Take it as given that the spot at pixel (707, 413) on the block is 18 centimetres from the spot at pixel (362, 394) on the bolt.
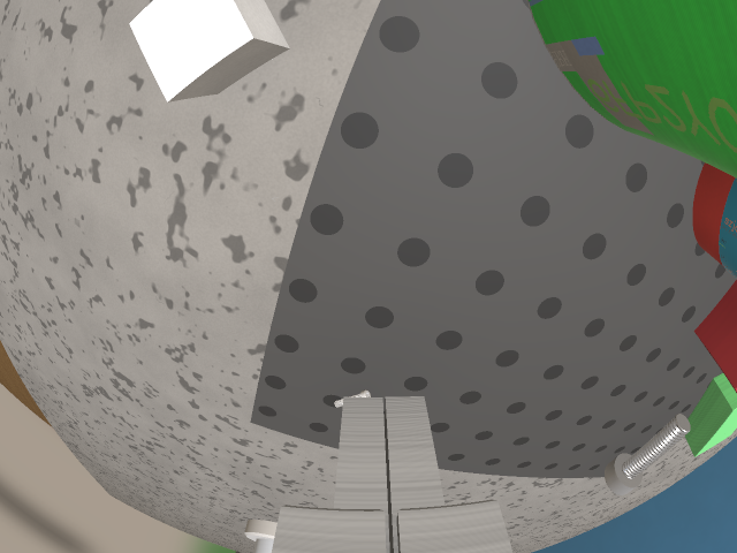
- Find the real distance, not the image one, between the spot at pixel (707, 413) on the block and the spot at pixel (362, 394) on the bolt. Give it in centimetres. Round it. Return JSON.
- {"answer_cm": 18}
